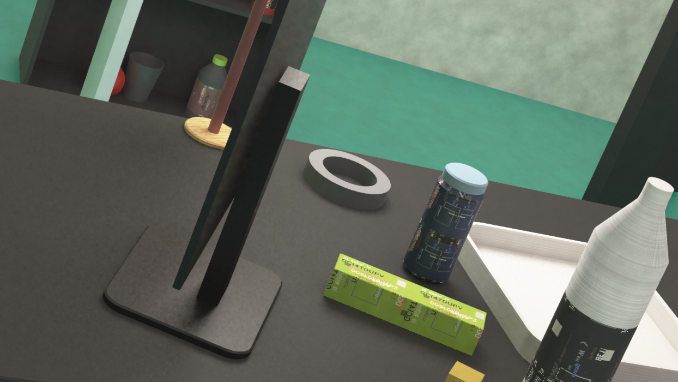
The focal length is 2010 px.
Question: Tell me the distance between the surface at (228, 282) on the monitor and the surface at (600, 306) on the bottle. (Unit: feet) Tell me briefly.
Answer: Around 1.3 feet, point to point.

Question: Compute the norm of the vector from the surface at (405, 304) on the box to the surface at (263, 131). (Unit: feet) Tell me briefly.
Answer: Looks like 1.1 feet.

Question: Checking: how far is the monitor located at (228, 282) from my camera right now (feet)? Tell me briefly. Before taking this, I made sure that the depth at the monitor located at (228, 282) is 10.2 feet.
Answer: That's given as 10.2 feet.

